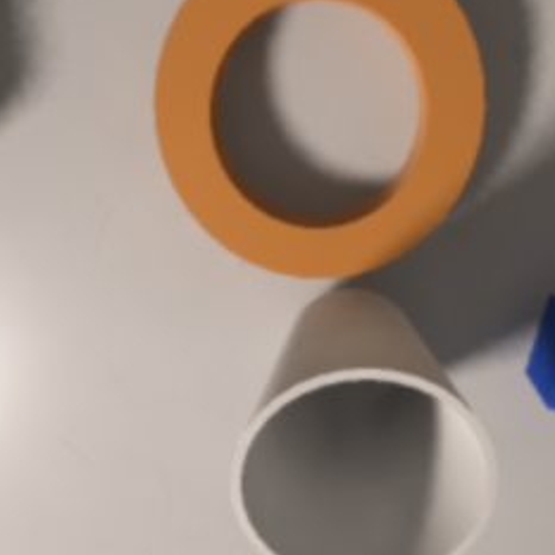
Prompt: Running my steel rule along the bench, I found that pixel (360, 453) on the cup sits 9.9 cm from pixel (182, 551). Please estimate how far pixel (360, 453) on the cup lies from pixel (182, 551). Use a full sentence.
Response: The straight-line distance between pixel (360, 453) on the cup and pixel (182, 551) is 9.9 cm.

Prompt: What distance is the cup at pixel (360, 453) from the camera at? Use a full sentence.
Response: The distance between the lens and the cup at pixel (360, 453) is 21 cm.

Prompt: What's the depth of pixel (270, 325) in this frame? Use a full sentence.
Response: The distance from the camera to pixel (270, 325) is 23.3 cm.

